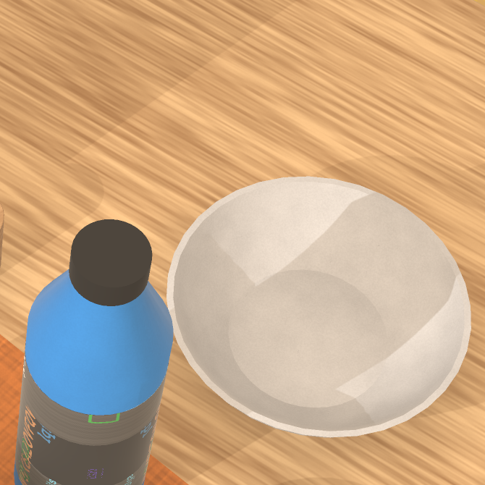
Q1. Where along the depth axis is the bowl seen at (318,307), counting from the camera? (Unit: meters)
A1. 0.986

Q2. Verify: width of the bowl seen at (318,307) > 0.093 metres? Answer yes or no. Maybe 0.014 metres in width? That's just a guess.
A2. yes

